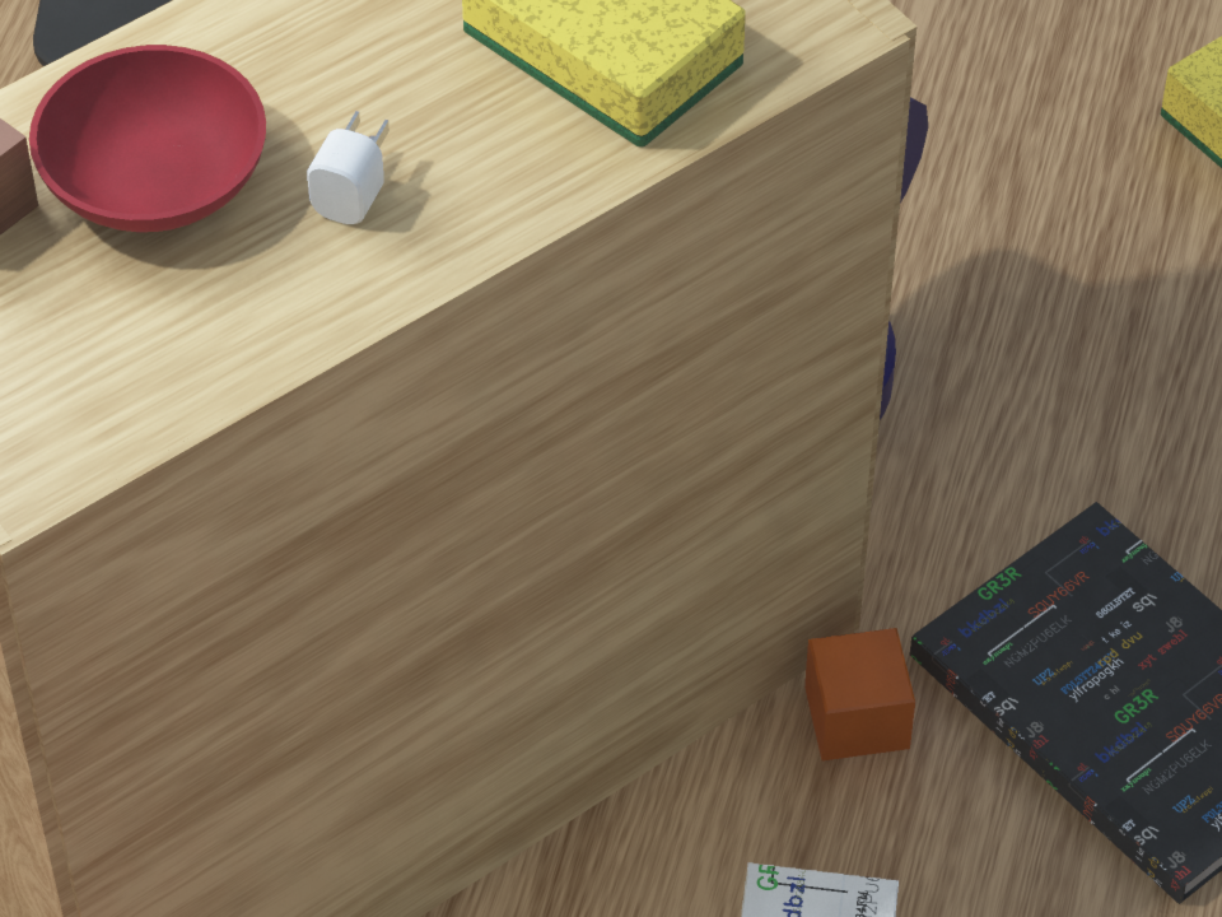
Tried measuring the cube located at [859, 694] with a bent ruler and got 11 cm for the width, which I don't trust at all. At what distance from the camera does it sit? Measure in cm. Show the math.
Physical span ≈ 5.2 cm
Edge pixels: (809, 701), (910, 687)
Span in pixels = √((910 − 809)² + (701 − 687)²) = 102 px
Focal length ≈ 3700 px
Distance from the camera = focal length × physical span / span in pixels = 3700 × 5.2 / 102 = 188.6 cm
